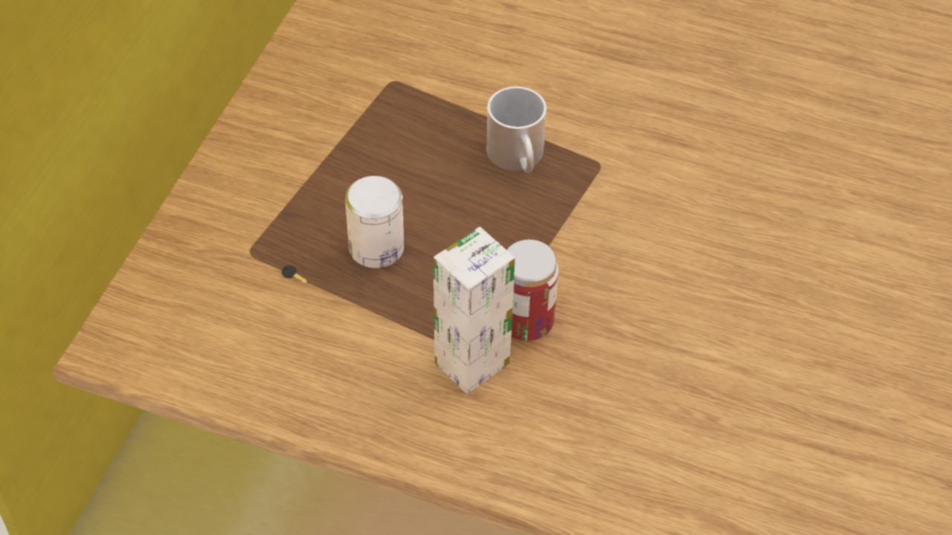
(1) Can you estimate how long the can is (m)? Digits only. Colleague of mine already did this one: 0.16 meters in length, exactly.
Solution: 0.16
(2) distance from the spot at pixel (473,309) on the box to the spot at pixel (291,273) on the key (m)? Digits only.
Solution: 0.44
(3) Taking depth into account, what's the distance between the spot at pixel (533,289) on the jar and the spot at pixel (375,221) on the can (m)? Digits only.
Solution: 0.3
